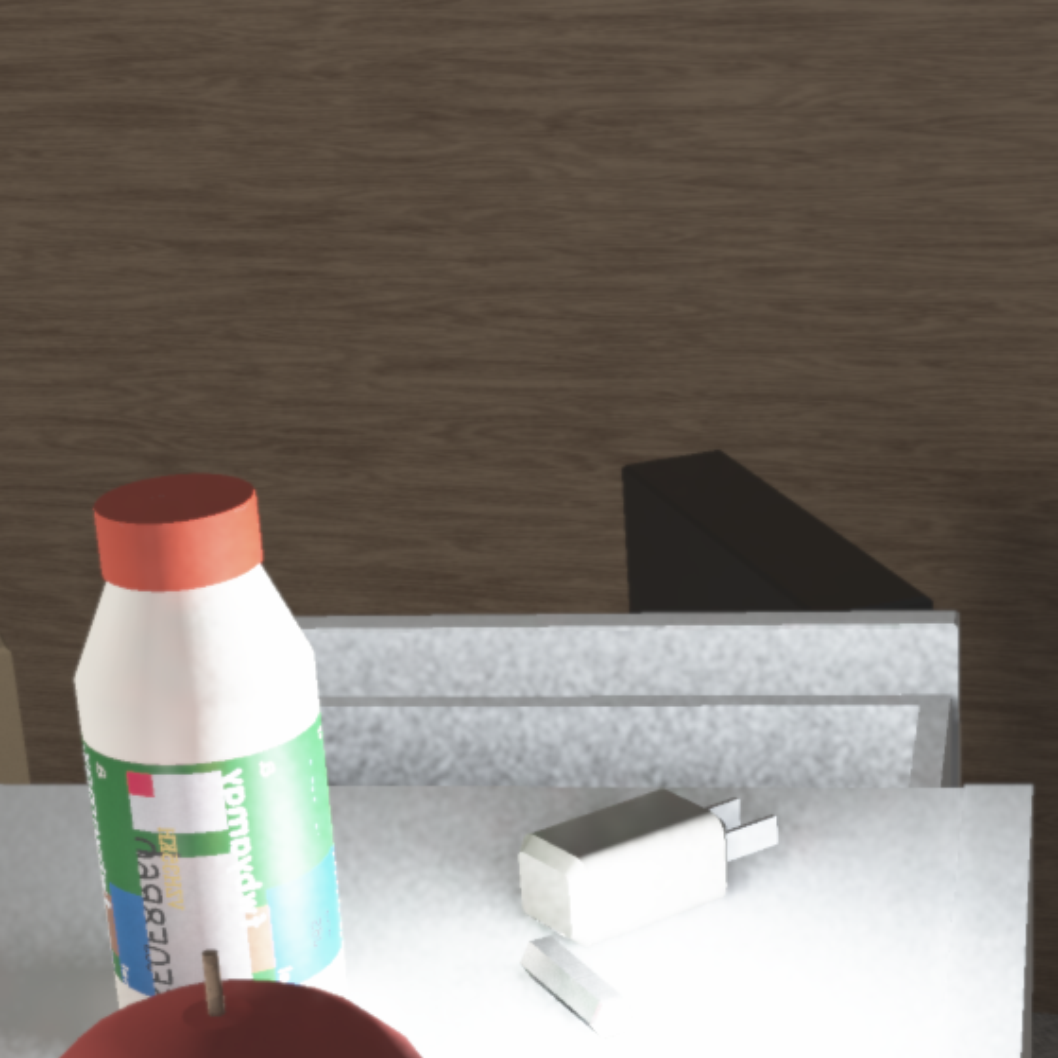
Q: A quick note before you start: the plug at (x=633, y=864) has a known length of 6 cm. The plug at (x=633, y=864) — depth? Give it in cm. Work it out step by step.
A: Physical size = 6.0 cm, as given
Endpoints: (521, 902), (773, 816)
Size in pixels = sqrt((773 - 521)^2 + (902 - 816)^2) = 266 px
Focal length: about 3040 px
Distance = focal length * physical size / size in pixels = 3040 * 6.0 / 266 = 68.6 cm
